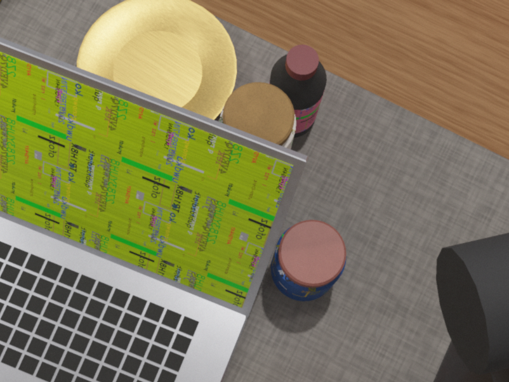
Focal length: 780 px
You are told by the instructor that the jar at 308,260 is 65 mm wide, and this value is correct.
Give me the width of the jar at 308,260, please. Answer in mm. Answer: The answer is 65 mm.
